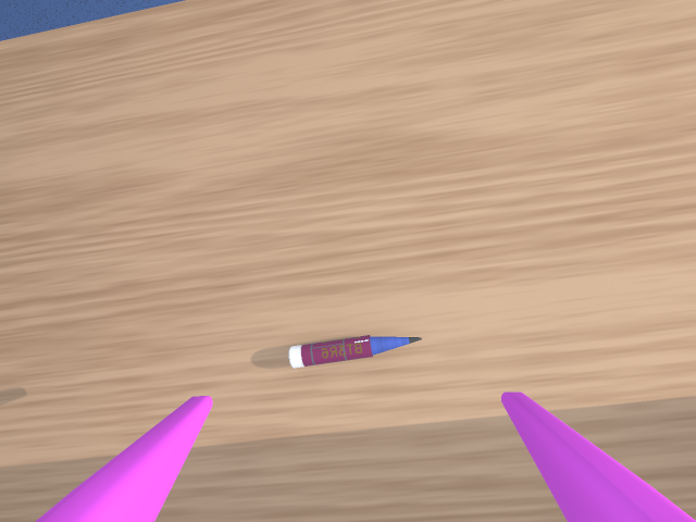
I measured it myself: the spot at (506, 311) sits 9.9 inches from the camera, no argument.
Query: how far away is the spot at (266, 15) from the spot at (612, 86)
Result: It comes to 10.1 inches.
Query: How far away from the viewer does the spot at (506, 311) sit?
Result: It's 9.9 inches.
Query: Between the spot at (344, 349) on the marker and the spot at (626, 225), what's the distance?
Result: I get 7.9 inches.
